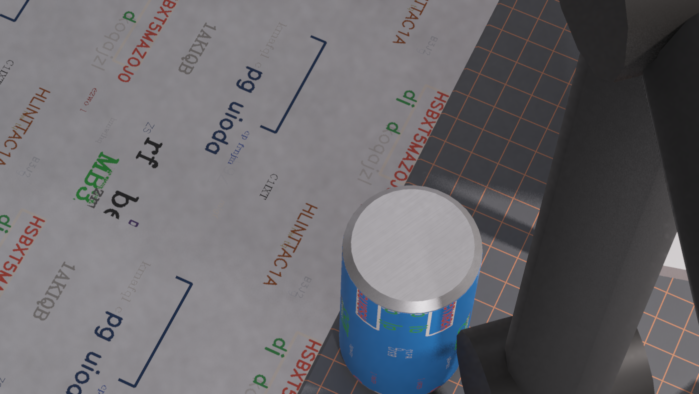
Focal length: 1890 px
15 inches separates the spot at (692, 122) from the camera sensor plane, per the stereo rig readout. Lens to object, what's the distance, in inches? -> 15 inches.
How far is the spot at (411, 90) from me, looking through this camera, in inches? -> 56 inches.
